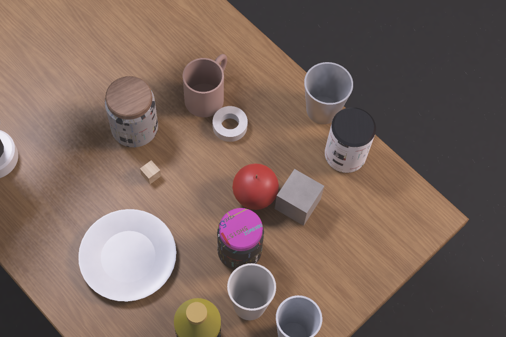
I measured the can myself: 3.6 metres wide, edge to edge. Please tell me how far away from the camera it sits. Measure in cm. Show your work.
3.6 metres can't be right, so I'll go by the picture.
True size: about 7.1 cm
Endpoints: (328, 134), (370, 145)
Apparent size = sqrt((370 - 328)^2 + (145 - 134)^2) = 43 px
Focal length: about 850 px
Depth = focal length * true size / apparent size = 850 * 7.1 / 43 = 140.3 cm
